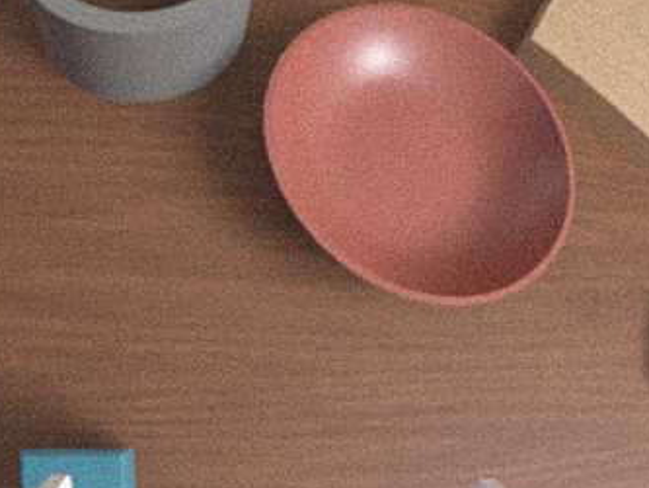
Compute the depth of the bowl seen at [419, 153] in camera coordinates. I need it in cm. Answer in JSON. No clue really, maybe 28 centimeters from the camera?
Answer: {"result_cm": 25.7}
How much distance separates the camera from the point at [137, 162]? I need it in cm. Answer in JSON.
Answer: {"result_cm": 22.8}
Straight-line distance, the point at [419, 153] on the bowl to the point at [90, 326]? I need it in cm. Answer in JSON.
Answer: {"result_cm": 15.8}
